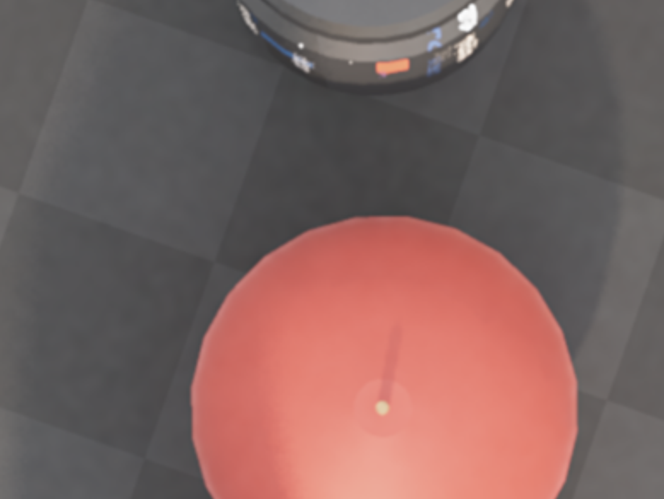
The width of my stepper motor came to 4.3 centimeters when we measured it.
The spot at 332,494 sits 66 centimeters from the camera.
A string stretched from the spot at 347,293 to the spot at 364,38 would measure 5 centimeters.
